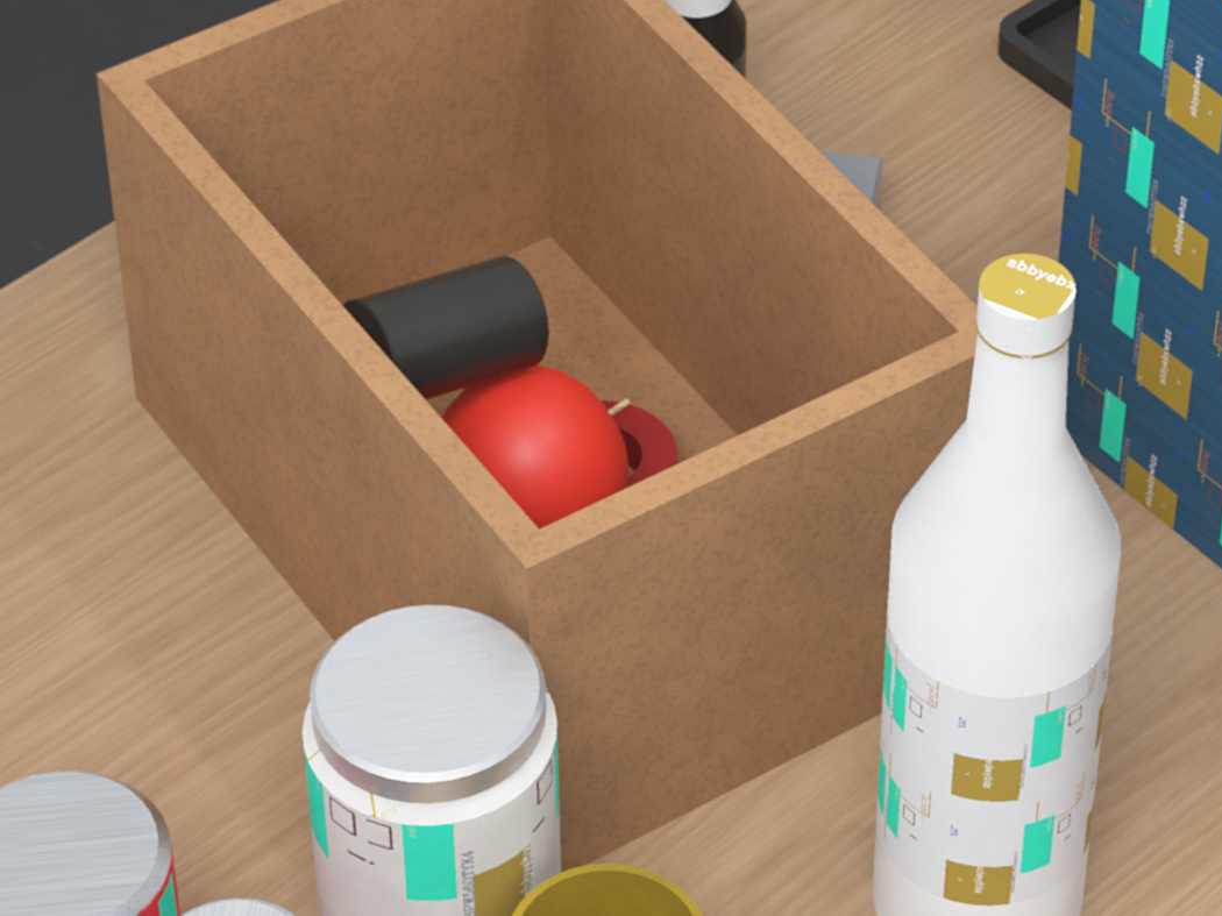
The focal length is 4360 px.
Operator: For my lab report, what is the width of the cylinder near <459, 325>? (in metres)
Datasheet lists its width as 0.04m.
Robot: 0.04m wide.
